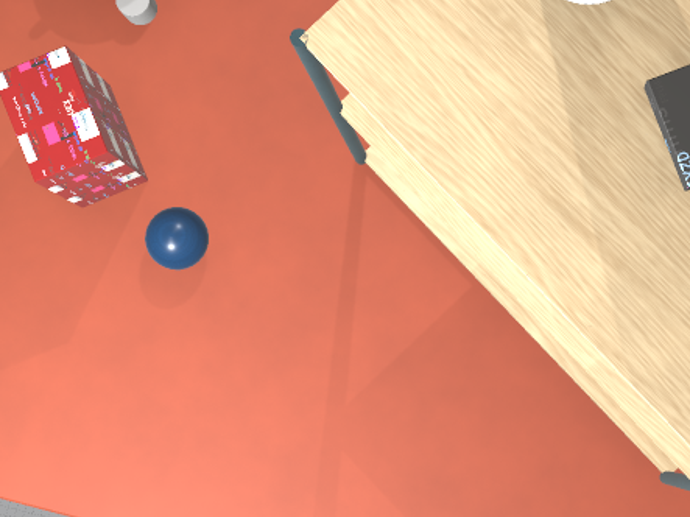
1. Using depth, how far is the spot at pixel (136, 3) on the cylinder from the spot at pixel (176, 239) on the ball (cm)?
21 centimetres
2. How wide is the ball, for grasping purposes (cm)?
5 centimetres
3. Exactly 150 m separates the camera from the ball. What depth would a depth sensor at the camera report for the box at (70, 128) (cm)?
141 centimetres
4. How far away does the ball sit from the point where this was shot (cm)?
I think there's been a mix-up: it looks like 151 centimetres, not 150 m.
